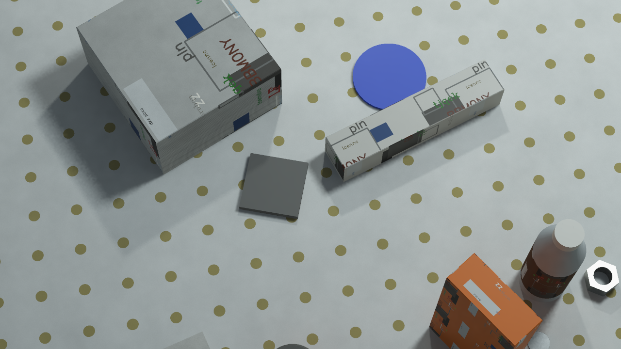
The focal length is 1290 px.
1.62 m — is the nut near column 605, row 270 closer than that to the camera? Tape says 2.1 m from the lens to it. Nope
